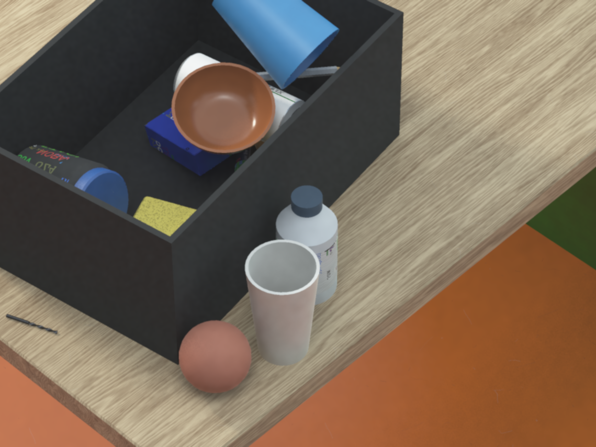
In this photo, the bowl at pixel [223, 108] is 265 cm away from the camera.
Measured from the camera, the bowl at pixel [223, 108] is 265 cm away.
